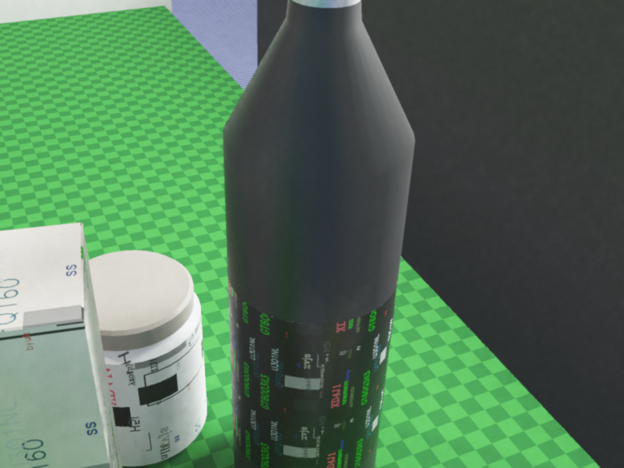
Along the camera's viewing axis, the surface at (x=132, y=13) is 1.175 m out.
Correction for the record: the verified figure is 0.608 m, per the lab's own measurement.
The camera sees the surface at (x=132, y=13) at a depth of 0.608 m.
